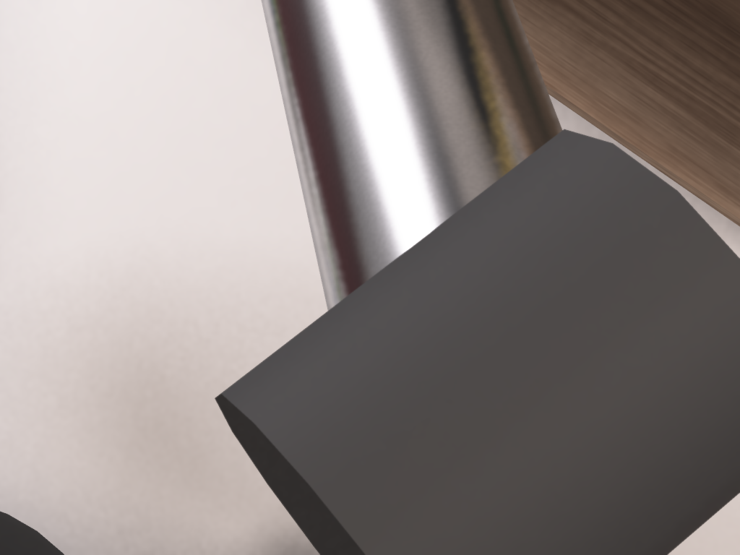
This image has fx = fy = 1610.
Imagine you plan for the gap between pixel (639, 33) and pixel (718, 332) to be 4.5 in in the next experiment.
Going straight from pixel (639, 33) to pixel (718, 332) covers 23.4 in.
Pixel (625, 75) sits 30.9 in from the camera.
